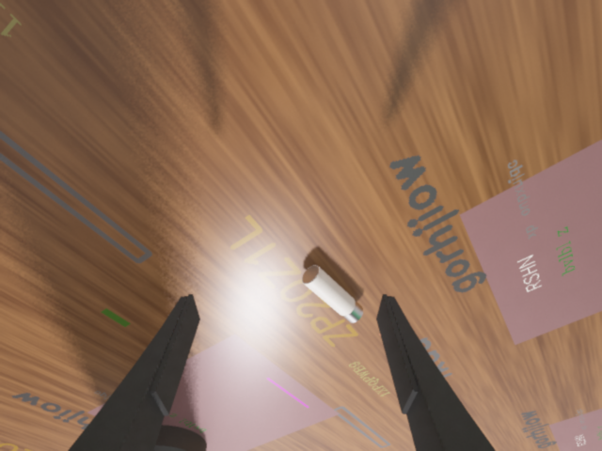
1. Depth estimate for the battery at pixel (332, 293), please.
180 mm
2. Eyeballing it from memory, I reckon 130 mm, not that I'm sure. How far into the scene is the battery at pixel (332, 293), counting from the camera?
180 mm
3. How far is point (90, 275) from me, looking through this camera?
178 mm
